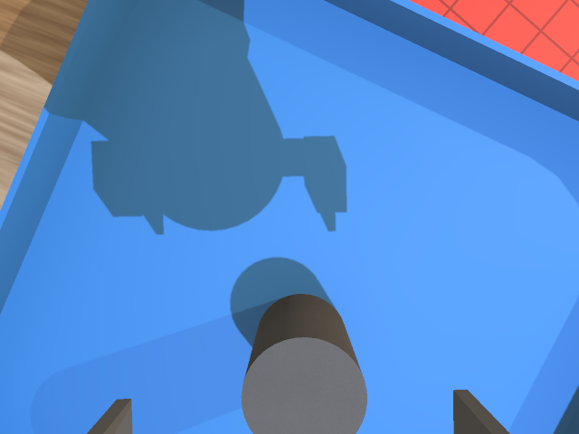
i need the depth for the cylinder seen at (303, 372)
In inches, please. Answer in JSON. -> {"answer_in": 6.6}
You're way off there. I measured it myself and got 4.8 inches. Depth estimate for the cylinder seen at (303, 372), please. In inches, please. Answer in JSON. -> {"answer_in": 4.8}
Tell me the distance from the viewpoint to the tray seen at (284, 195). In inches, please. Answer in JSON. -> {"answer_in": 6.6}
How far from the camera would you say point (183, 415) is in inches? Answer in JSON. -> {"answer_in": 6.9}
